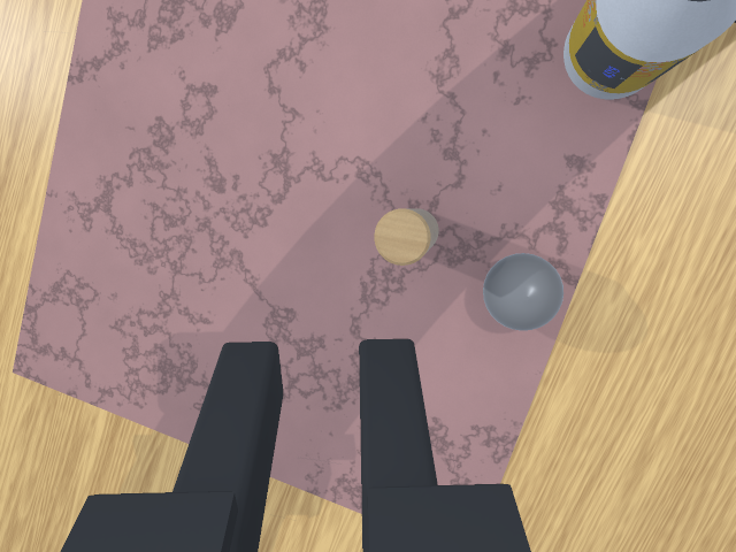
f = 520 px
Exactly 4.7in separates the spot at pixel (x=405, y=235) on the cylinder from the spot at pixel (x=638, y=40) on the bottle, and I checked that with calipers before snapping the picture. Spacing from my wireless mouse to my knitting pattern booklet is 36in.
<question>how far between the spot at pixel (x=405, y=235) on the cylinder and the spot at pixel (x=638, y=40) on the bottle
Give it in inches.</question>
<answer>4.7in</answer>
